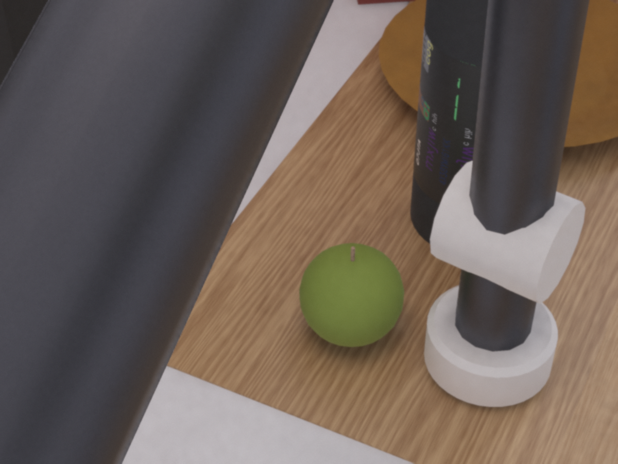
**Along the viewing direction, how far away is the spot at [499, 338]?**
64.6 cm.

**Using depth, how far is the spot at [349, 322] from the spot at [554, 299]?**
15.2 cm.

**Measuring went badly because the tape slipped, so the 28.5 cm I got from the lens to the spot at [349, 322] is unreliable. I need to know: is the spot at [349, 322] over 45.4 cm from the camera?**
Yes.

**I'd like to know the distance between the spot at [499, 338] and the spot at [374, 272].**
8.4 cm.

